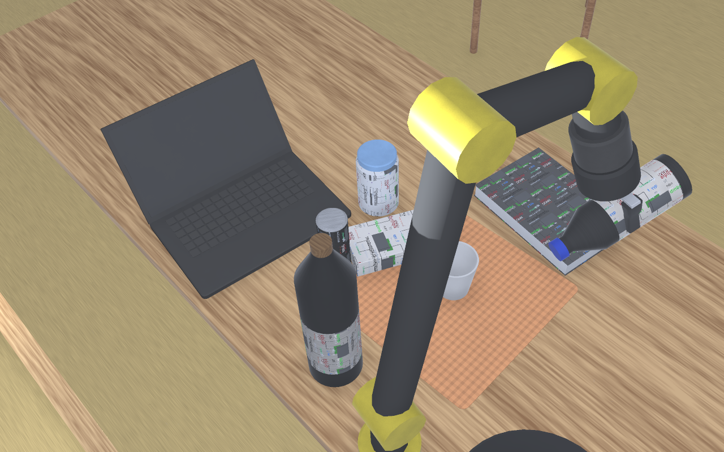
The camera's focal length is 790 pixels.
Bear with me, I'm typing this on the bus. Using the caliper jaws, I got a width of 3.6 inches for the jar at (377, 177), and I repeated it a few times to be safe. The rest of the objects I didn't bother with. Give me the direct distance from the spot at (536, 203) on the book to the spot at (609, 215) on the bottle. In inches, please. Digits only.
19.5
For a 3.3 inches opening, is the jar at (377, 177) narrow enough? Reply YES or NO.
NO
